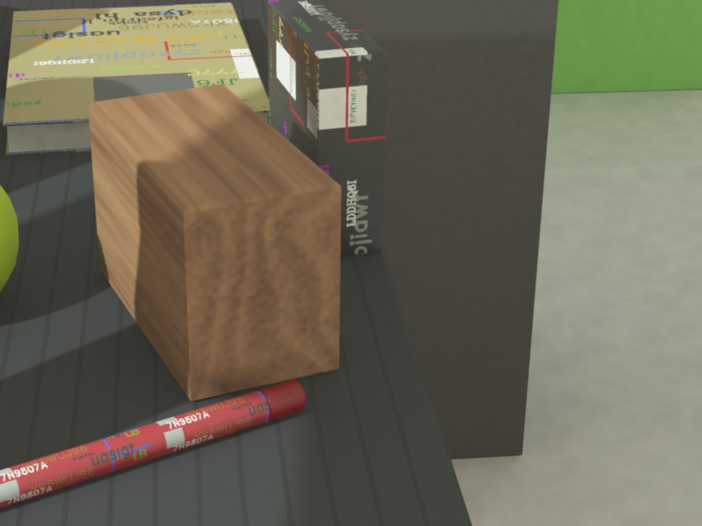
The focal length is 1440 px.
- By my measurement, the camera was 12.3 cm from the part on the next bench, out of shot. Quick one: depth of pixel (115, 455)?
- 43.1 cm
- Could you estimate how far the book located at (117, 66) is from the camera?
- 73.1 cm
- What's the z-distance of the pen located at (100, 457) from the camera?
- 42.9 cm
